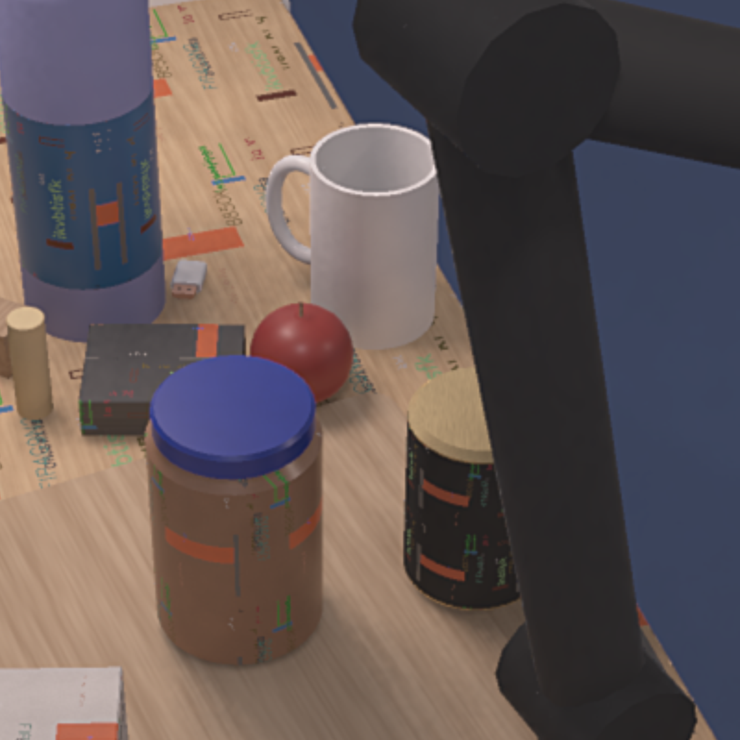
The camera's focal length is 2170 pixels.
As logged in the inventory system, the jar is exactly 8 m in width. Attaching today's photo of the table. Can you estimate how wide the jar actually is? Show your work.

8 m can't be right, so I'll go by the picture.
Distance from the camera ≈ 105.9 cm
Edges: (151, 512), (323, 506)
Size in the image = sqrt((323 - 151)^2 + (512 - 506)^2) = 172 px
True size = distance from the camera * size in the image / focal length = 105.9 * 172 / 2170 = 8.4 cm
